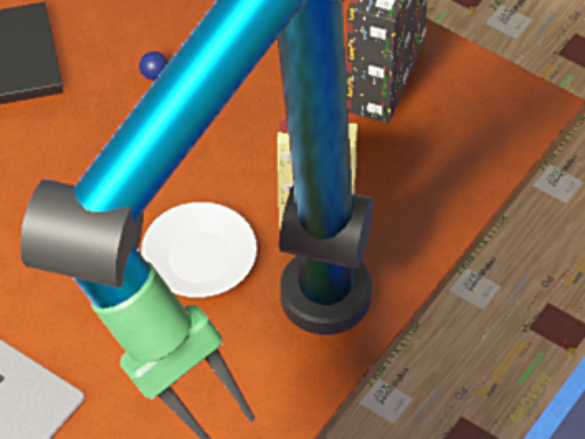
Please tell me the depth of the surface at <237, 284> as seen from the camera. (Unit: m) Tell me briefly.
2.54 m from the camera.

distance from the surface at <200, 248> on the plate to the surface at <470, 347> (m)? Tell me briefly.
Straight line: 0.95 m.

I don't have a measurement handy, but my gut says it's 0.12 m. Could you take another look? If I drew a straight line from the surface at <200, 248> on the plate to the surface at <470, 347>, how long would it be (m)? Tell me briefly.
approx 0.95 m

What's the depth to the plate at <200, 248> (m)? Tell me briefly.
It's 2.57 m away.

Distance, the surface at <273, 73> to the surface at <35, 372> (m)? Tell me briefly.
Roughly 0.56 m in a straight line.

